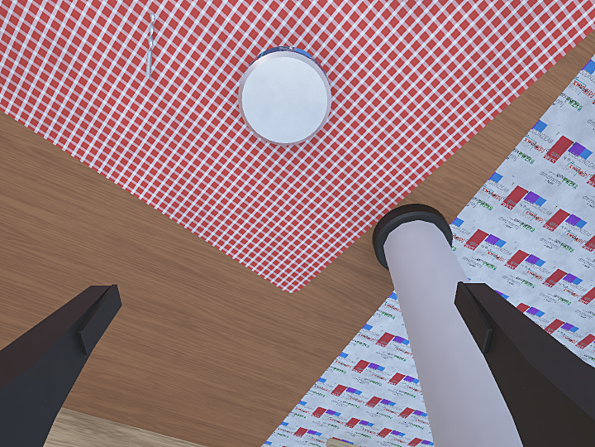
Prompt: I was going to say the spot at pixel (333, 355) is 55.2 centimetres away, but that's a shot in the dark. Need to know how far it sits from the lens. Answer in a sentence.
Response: The distance between the lens and the spot at pixel (333, 355) is 60 centimetres.

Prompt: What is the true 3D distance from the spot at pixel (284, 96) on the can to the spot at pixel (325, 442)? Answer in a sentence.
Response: Between the spot at pixel (284, 96) on the can and the spot at pixel (325, 442), the distance is 191.5 centimetres.

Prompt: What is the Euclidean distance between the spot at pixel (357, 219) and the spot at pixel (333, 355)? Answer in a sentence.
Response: The direct distance between the spot at pixel (357, 219) and the spot at pixel (333, 355) works out to 23.5 centimetres.

